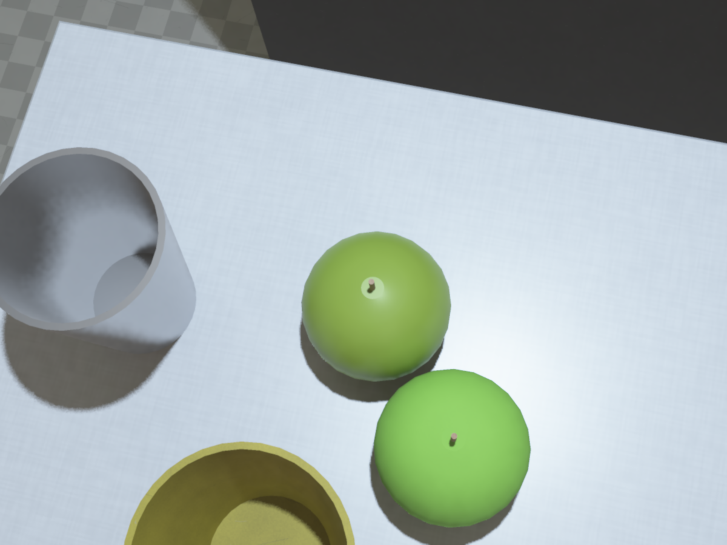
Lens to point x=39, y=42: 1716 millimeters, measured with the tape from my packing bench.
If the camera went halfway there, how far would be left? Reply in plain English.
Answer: Going by the figure you gave, it's 858 millimeters.
